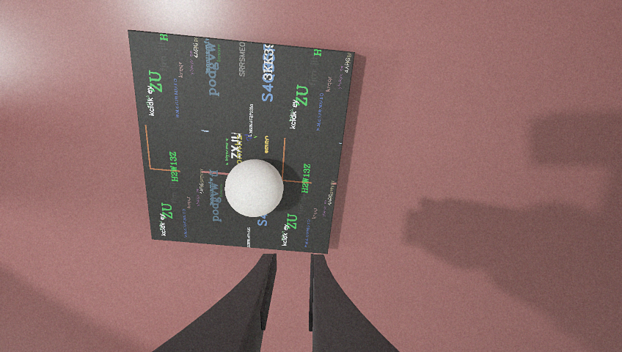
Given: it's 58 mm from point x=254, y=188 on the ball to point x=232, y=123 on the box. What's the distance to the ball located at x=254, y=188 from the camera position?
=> 217 mm
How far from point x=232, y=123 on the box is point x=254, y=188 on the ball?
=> 58 mm
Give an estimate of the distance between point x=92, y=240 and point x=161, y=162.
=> 129 mm
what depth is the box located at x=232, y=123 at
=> 242 mm
